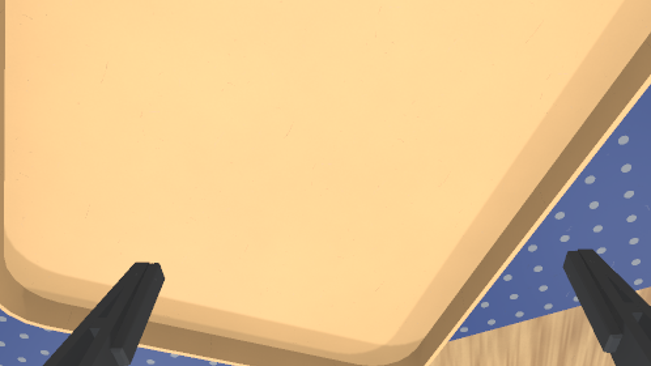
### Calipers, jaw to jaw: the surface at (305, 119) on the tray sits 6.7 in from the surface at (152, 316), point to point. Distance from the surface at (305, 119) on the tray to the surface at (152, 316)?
6.7 in

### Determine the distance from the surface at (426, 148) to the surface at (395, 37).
2.3 in

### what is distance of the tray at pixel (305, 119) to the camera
9 in

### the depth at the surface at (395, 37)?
8 in

